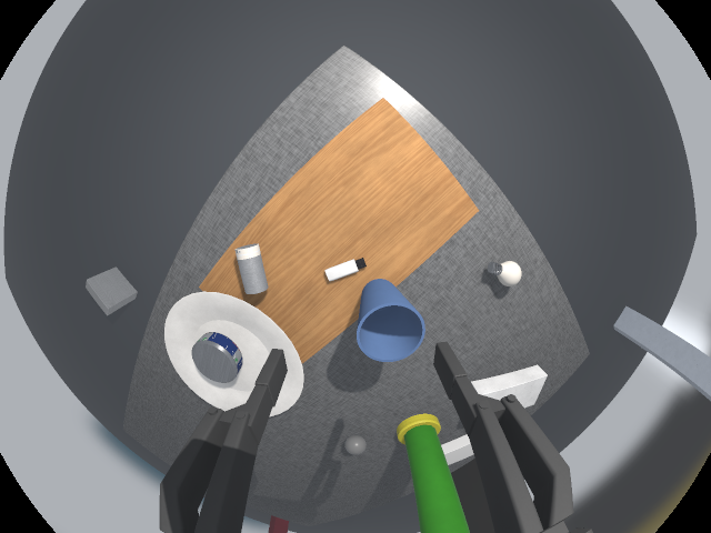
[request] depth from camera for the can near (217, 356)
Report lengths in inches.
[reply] 12.8
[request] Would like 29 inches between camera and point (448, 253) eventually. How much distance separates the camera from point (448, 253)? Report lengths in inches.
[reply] 13.1
